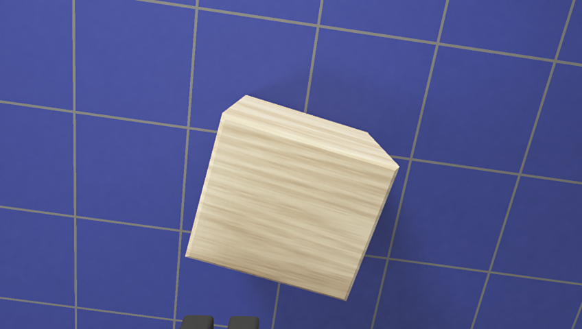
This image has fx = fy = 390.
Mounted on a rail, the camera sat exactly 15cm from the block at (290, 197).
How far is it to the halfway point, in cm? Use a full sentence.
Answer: That would be 7.5cm.
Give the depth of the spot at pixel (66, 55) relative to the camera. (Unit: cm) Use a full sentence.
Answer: Along the camera's viewing axis, the spot at pixel (66, 55) is 20.8cm out.
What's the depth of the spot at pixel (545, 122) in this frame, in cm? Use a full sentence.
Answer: The range from the camera to the spot at pixel (545, 122) is 21.5cm.
